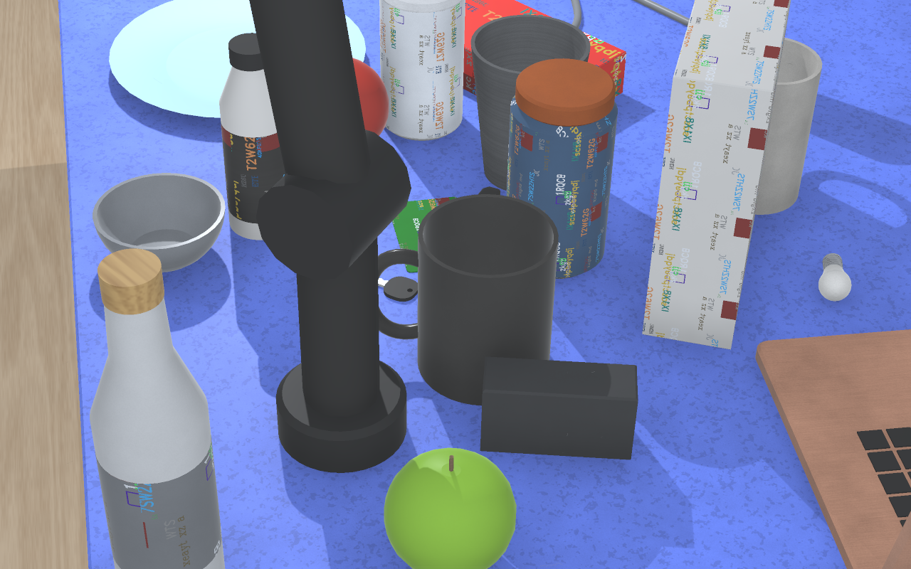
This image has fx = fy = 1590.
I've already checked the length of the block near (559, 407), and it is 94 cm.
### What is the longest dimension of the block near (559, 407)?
94 cm can't be right. It looks like about 94 millimeters.

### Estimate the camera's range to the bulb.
1106 millimeters

